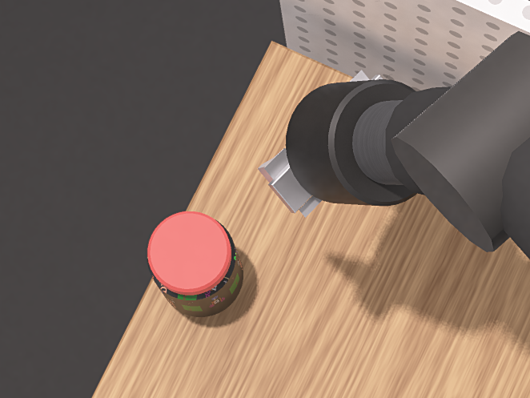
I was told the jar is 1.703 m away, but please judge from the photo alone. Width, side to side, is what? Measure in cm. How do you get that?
Depth: about 119.0 cm
Endpoints: (156, 283), (234, 244)
Size in pixels = sqrt((234 - 156)^2 + (283 - 244)^2) = 87 px
Focal length: about 1760 px
Real size = depth * size in pixels / focal length = 119.0 * 87 / 1760 = 5.9 cm
